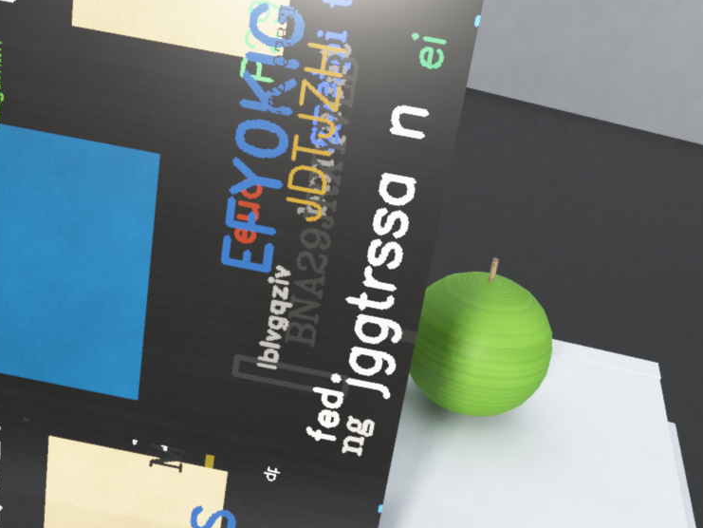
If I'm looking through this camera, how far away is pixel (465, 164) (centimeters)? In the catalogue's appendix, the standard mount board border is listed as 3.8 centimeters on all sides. approximately 291.8 centimeters
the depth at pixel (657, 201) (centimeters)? approximately 287.8 centimeters
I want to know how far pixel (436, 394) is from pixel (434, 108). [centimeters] approximately 18.7 centimeters
